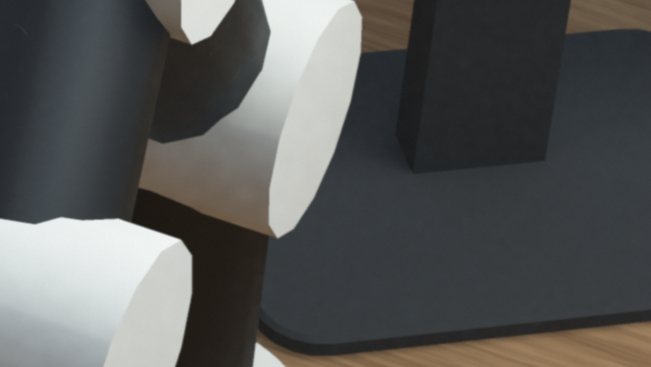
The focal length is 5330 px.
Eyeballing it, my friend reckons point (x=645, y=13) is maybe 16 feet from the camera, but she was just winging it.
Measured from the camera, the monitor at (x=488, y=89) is 6.8 feet away.
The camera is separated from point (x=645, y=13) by 7.3 feet.
